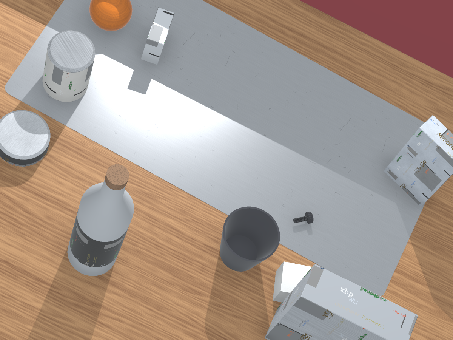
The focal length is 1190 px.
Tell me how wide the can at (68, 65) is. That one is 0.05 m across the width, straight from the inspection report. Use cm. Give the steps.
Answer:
Physical size = 5.0 cm, as given
Answer: 5.0 cm
